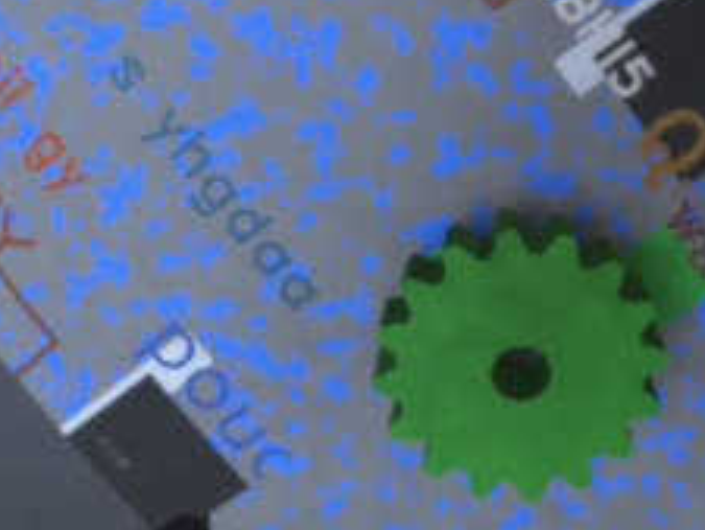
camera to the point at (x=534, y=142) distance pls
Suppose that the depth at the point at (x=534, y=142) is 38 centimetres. 38 centimetres
